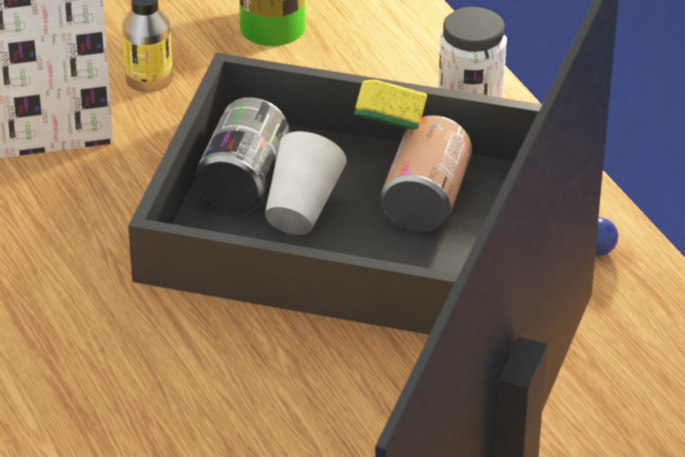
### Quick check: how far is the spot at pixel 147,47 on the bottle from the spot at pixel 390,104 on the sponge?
1.1ft

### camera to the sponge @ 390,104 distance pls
8.3ft

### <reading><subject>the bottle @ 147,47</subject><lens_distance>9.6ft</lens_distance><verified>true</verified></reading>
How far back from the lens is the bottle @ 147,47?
9.6ft

